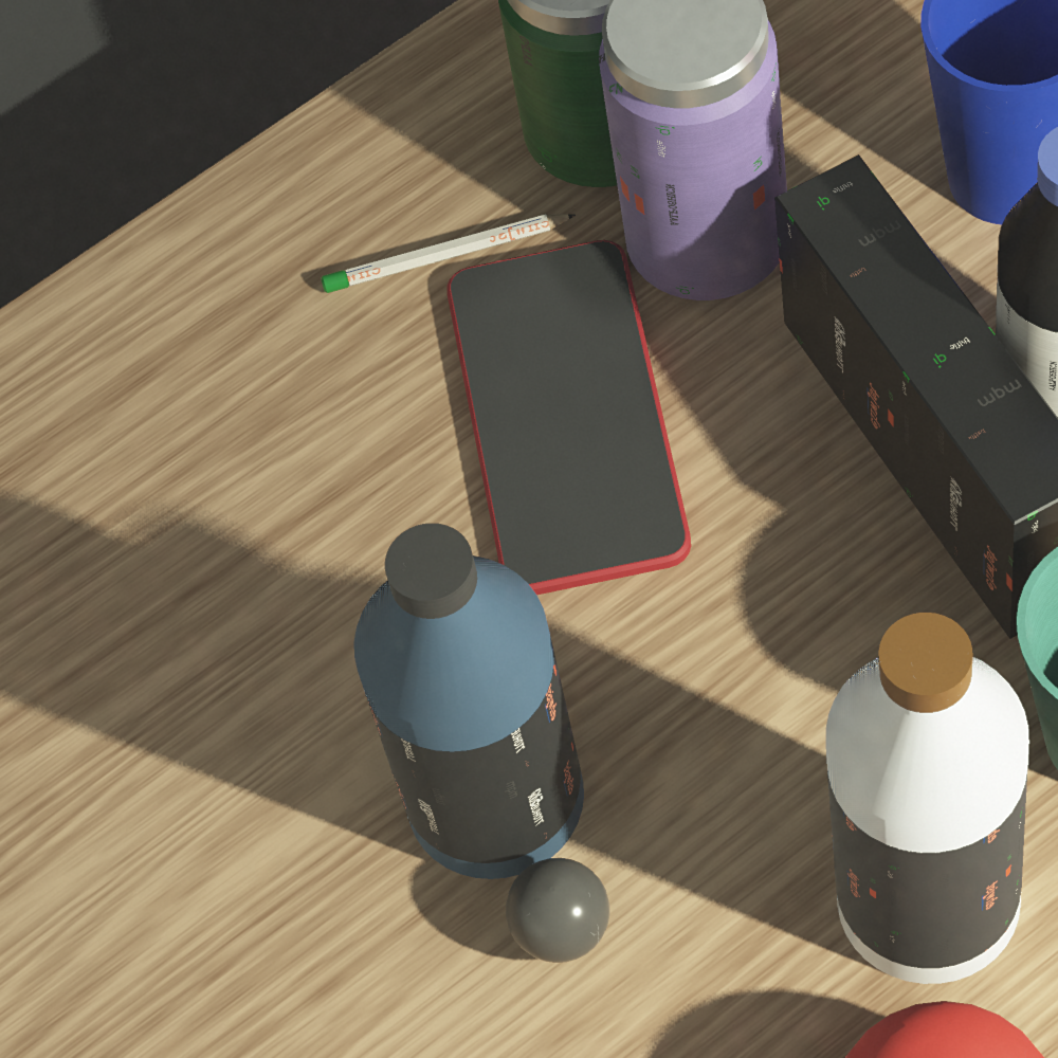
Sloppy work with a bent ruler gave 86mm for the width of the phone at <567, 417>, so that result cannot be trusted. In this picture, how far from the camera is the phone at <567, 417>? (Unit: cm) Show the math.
True size ≈ 7.7 cm
Endpoints: (475, 436), (658, 398)
Apparent size = √((658 - 475)² + (436 - 398)²) = 187 px
Focal length ≈ 3240 px
Depth = focal length × true size / apparent size = 3240 × 7.7 / 187 = 133.4 cm
